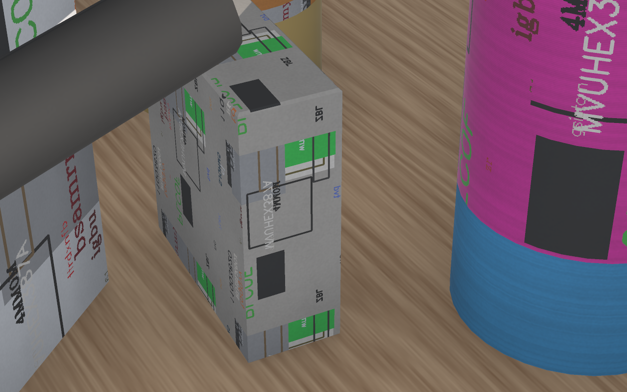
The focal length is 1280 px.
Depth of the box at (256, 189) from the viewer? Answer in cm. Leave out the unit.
33.3
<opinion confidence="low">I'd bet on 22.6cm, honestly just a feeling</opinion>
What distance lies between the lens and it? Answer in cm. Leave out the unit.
33.3
